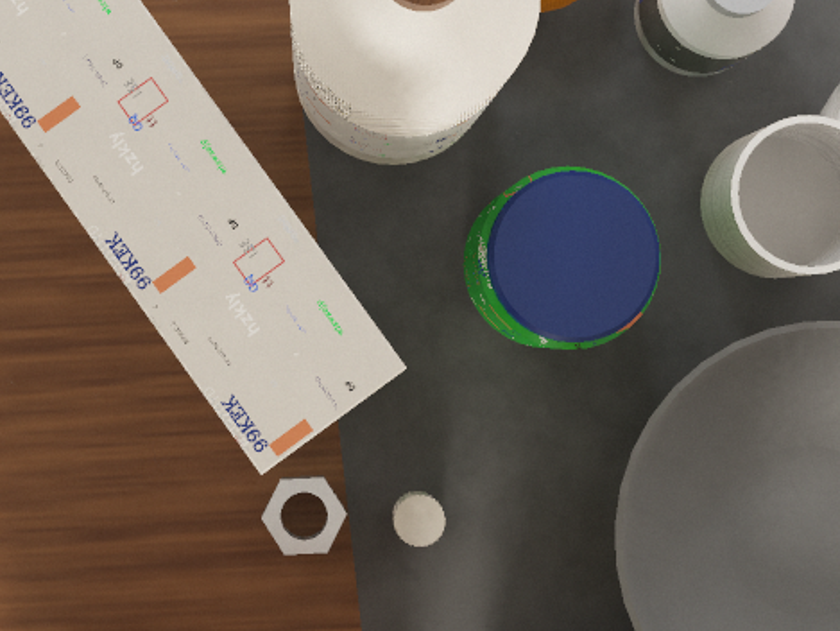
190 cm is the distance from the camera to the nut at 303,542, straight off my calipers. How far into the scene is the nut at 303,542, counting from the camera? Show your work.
Distance from the camera: about 190.0 cm (from the question)
So the depth is 190.0 cm.
